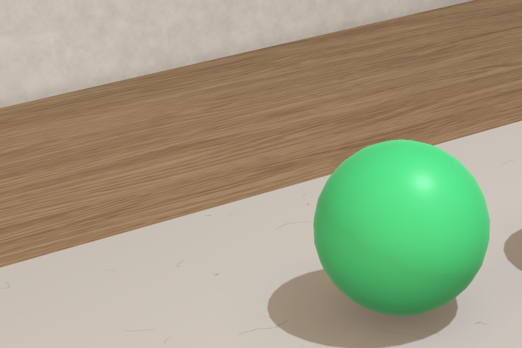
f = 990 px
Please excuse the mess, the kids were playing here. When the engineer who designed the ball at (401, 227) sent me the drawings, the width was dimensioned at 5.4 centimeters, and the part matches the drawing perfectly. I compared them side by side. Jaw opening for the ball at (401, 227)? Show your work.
Actual span: about 5.4 cm (as stated)
So the width is 5.4 cm.
